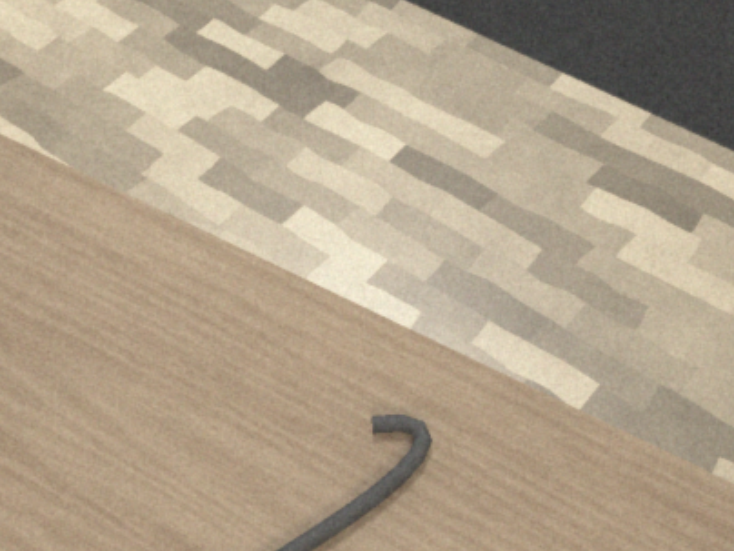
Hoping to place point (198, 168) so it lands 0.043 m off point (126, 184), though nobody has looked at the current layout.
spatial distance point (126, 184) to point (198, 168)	0.034 m
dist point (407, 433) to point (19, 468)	0.145 m
